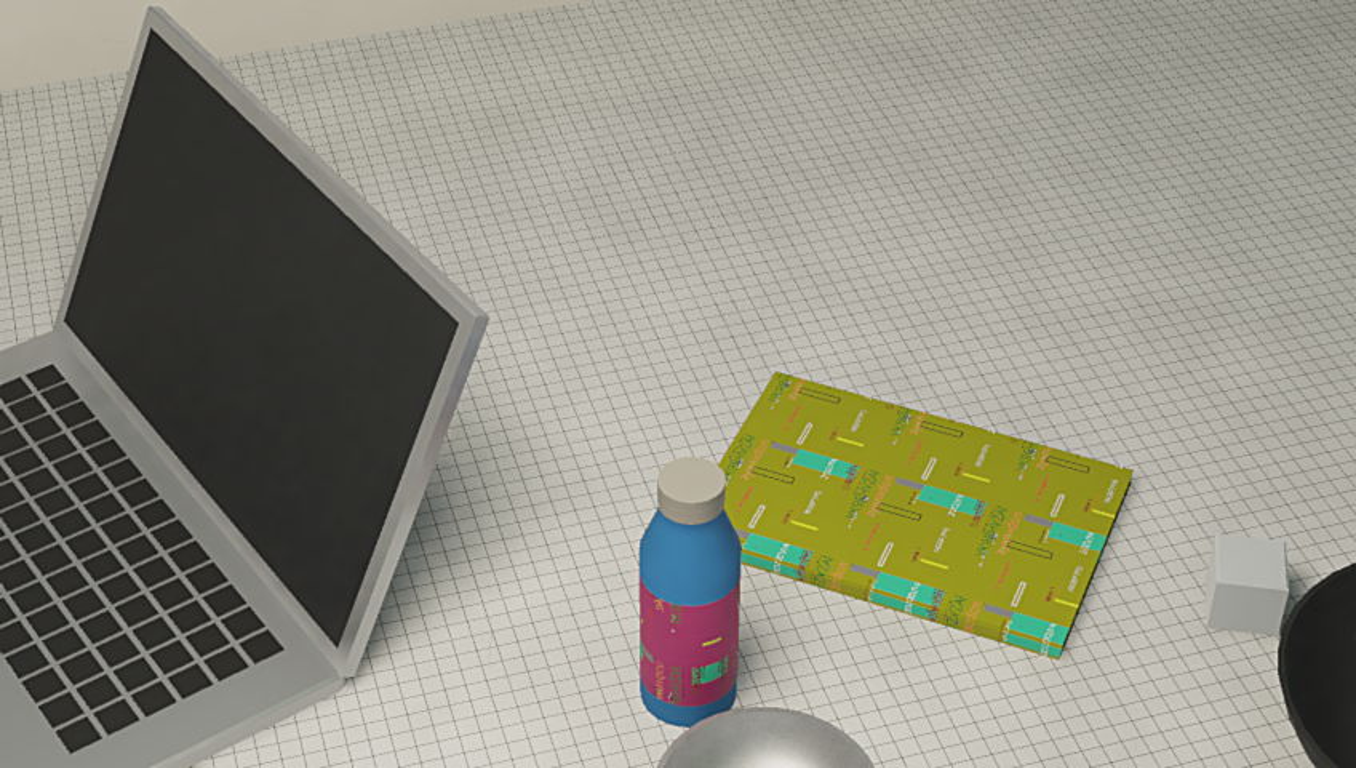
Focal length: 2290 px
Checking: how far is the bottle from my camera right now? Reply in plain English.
The camera is 1024 mm from the bottle.

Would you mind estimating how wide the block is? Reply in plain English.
My estimate is 39 mm.

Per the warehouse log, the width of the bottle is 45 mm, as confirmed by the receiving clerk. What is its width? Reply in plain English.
It's 45 mm, as stated.

